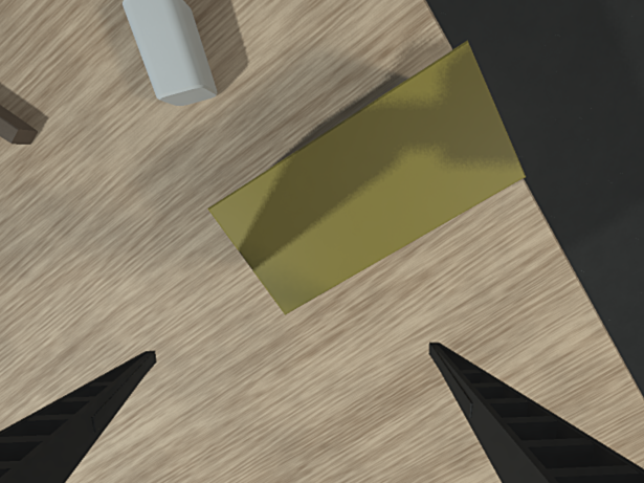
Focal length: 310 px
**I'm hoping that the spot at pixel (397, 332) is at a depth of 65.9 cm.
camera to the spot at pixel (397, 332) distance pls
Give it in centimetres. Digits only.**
22.7

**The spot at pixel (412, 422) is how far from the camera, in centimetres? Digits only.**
25

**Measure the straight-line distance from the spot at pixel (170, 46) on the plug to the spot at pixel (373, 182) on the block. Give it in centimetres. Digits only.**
11.9

